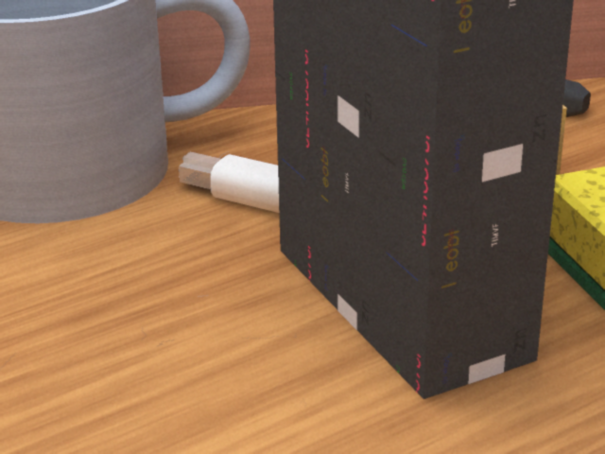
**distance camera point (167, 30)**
490 mm.

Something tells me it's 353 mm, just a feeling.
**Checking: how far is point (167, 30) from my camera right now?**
490 mm.

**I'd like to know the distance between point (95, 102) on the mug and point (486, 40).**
169 mm.

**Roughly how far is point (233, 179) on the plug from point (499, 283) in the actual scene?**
133 mm.

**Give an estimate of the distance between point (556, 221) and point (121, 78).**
156 mm.

